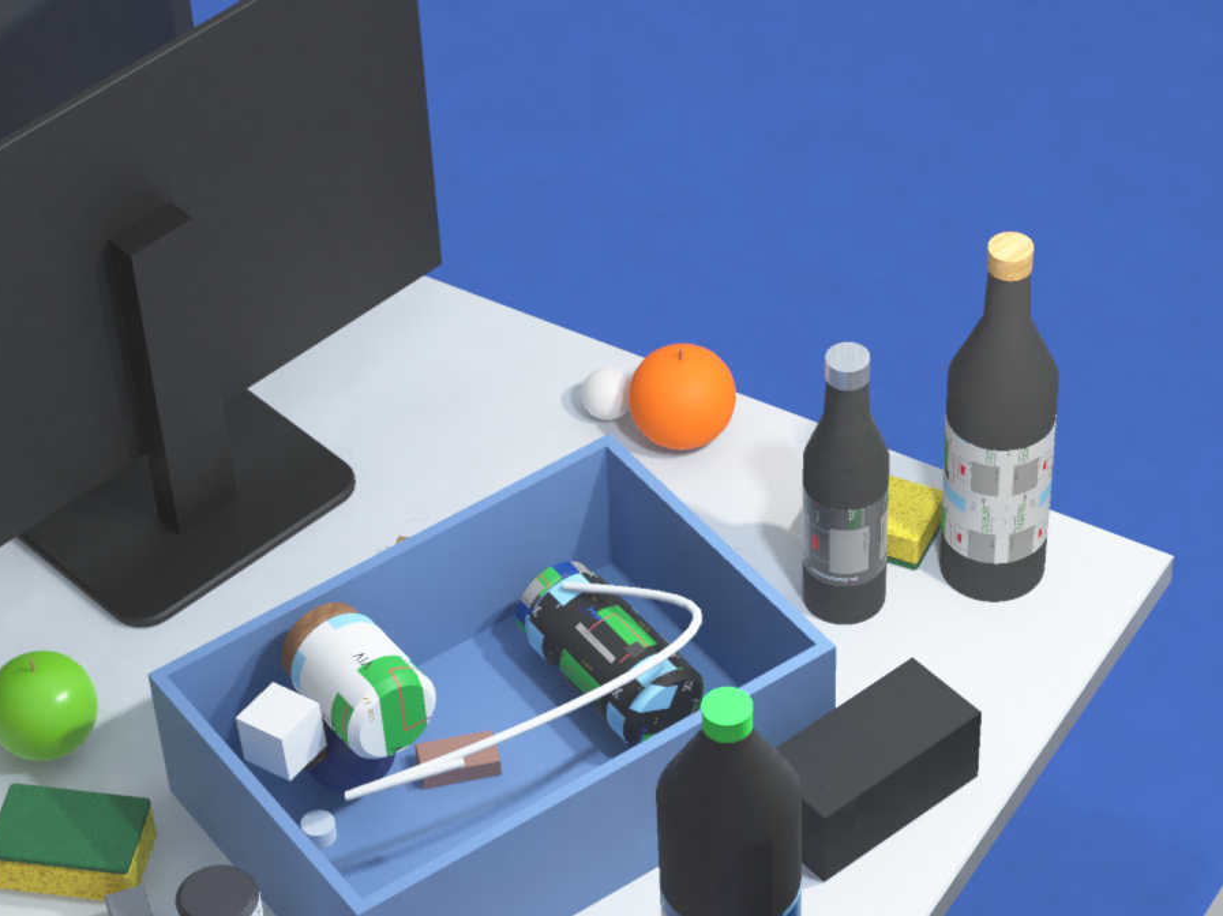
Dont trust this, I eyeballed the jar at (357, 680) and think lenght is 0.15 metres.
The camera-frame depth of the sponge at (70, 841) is 2.44 metres.
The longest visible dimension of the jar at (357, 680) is 0.11 metres.
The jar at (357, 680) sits 2.4 metres from the camera.
